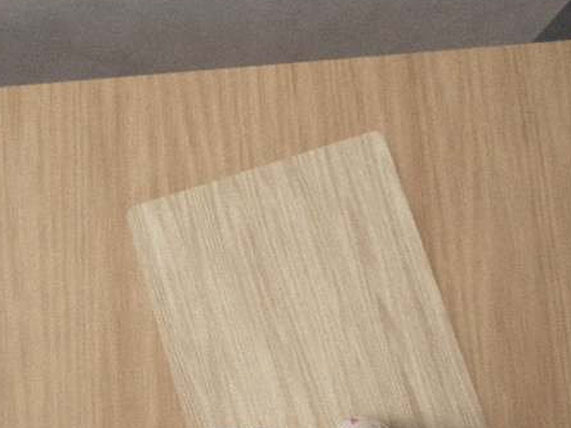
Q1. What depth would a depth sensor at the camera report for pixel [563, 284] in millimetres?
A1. 486 mm

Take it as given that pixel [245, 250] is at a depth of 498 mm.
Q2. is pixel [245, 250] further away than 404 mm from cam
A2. yes

